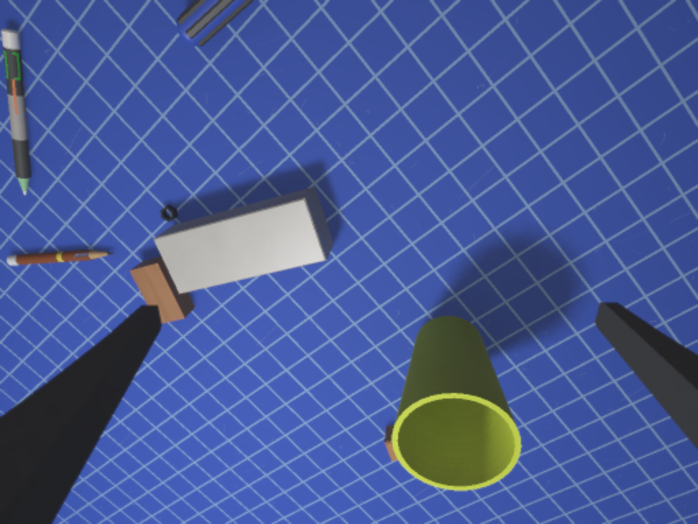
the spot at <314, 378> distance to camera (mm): 363
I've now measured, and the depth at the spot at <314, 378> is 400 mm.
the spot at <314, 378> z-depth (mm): 400
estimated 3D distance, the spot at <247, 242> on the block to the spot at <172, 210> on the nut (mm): 71
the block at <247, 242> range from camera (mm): 324
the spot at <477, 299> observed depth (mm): 348
